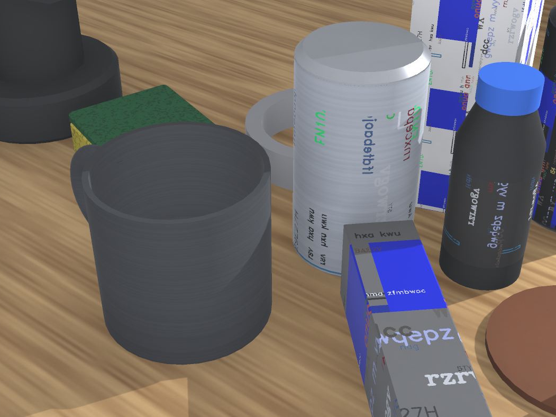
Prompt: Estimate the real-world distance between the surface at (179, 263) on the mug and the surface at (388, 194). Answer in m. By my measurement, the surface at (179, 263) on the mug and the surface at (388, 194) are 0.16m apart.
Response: 0.16 m

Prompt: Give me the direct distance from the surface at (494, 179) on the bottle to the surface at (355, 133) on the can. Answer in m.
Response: 0.097 m

